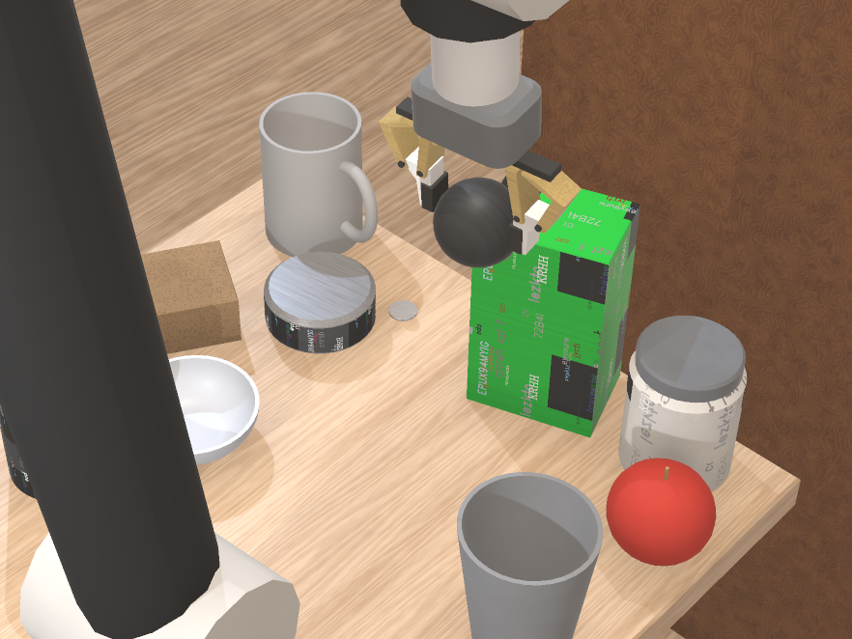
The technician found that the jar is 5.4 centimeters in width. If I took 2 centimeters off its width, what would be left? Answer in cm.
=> That comes to 3.4 centimeters.
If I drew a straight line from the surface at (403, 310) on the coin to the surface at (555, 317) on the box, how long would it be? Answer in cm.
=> I get 13.6 centimeters.
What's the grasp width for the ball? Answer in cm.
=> 3.5 centimeters
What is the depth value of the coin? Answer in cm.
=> Depth: 97.9 centimeters.
